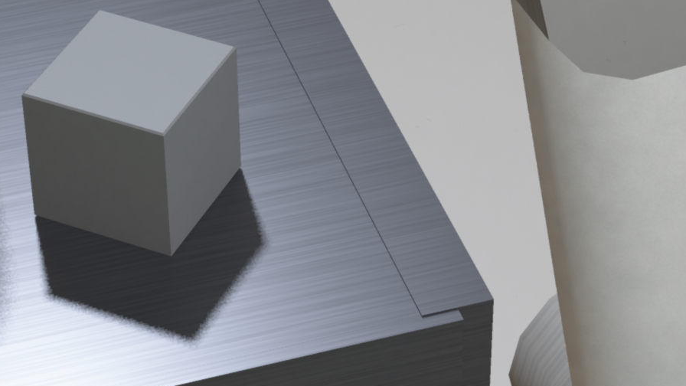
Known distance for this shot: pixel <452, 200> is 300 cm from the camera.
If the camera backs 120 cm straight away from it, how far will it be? 420 cm
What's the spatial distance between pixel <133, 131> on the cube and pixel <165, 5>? around 12.4 cm
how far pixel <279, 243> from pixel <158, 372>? around 6.1 cm
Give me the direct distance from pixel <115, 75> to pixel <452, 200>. around 230.5 cm
